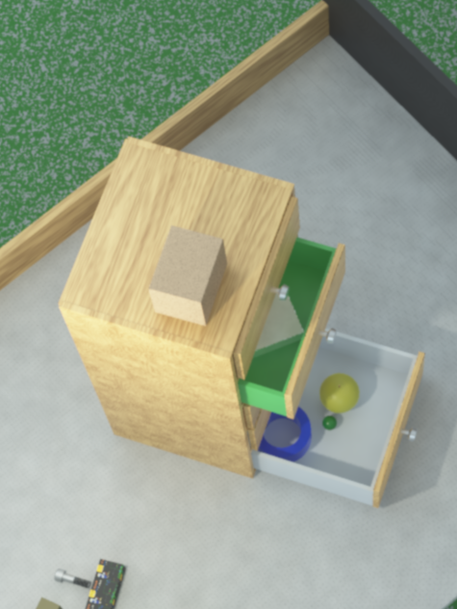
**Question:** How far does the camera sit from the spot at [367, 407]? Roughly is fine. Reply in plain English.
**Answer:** The distance from the camera to the spot at [367, 407] is 11 ft.

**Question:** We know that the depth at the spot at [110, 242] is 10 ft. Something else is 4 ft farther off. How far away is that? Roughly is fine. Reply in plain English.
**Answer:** That comes to 14 ft.

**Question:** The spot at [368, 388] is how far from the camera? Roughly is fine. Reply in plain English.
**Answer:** The spot at [368, 388] sits 12 ft from the camera.

